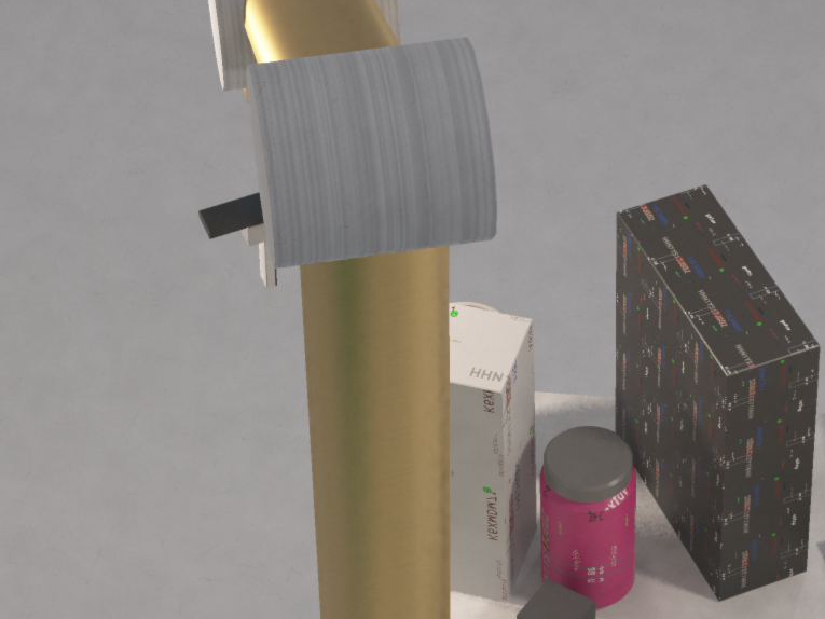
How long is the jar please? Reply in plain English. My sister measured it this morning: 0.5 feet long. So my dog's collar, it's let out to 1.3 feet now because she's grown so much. The answer is 0.5 feet.
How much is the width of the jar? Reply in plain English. 0.3 feet wide.
